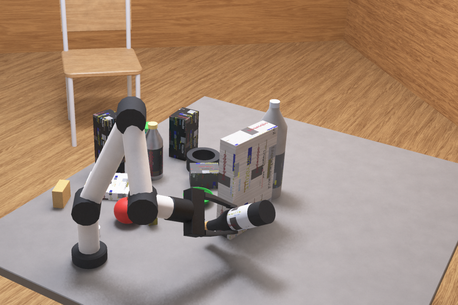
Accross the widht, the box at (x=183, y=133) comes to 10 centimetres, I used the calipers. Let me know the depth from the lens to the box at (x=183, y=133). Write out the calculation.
True size ≈ 10.0 cm (given)
Edges: (169, 133), (198, 134)
Apparent size = √((198 − 169)² + (134 − 133)²) = 29 px
Focal length ≈ 660 px
Depth = focal length × true size ÷ apparent size = 660 × 10.0 ÷ 29 = 227.6 cm
